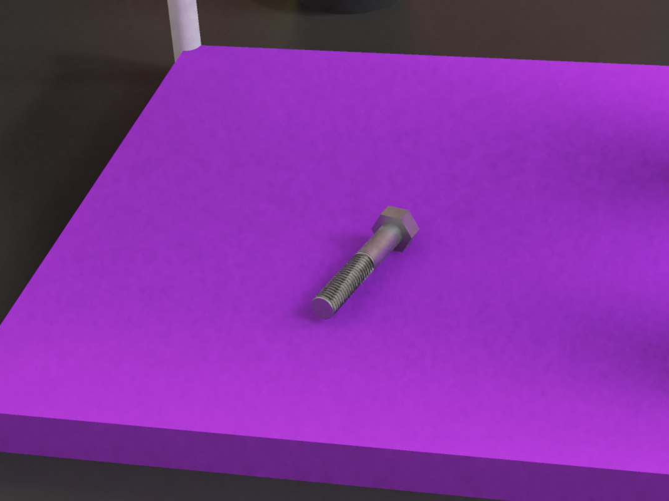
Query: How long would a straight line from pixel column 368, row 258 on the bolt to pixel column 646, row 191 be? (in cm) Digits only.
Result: 10.5
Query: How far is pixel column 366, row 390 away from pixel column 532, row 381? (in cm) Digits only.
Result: 4.7
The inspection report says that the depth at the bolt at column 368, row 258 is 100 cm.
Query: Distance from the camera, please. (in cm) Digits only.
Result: 100
